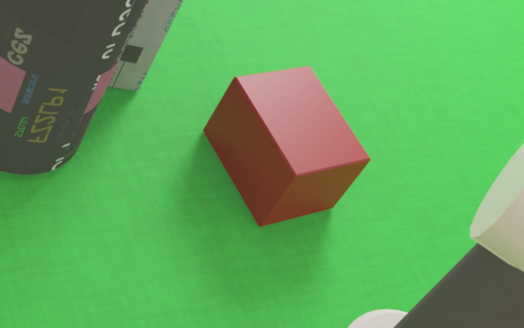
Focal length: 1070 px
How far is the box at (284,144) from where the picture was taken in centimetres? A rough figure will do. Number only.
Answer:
50
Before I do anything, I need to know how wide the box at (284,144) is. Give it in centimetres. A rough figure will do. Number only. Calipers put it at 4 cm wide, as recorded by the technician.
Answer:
4
